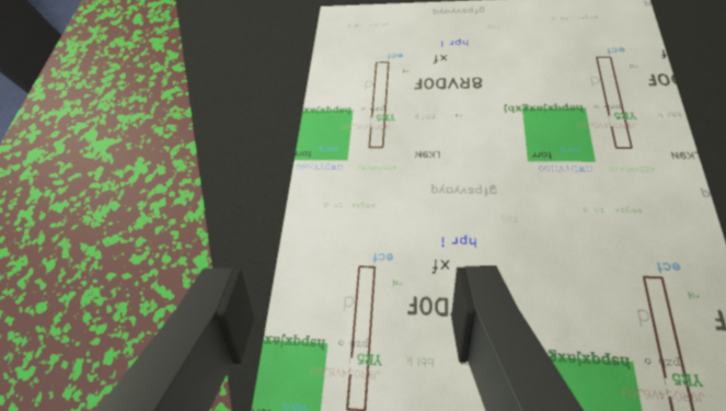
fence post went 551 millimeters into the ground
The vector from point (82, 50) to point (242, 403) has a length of 266 millimeters.
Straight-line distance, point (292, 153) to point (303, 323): 94 millimeters.
